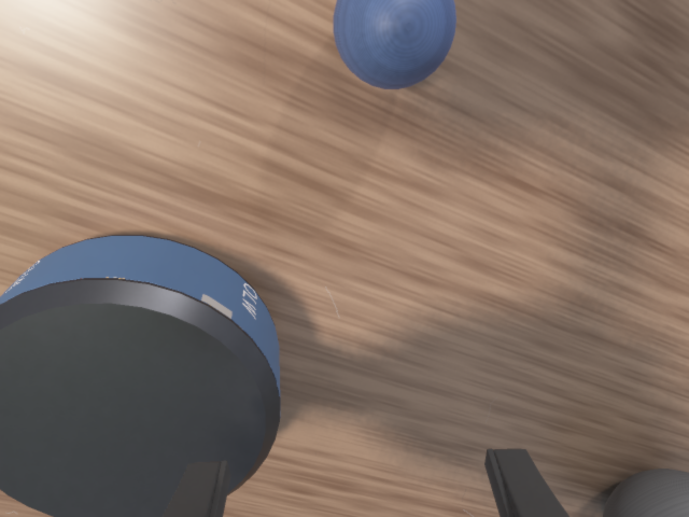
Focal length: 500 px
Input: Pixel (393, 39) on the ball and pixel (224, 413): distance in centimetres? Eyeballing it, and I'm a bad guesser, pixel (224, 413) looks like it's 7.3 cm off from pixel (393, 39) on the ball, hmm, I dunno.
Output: 10.2 cm
